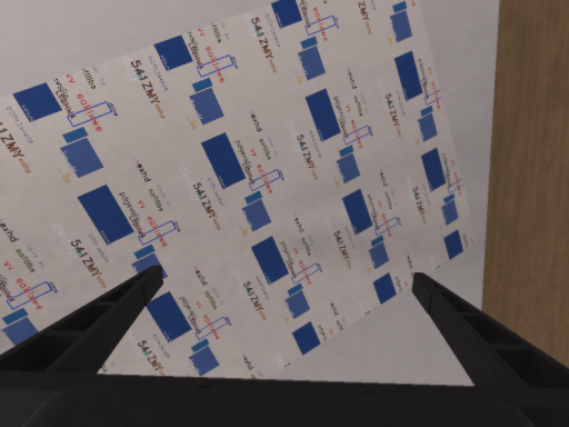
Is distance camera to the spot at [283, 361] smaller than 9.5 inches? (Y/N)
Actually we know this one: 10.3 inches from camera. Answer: N
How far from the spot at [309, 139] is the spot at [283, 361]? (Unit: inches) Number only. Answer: 6.6
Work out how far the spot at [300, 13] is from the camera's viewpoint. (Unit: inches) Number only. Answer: 8.7
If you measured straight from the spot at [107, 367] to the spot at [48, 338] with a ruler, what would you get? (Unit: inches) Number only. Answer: 5.1
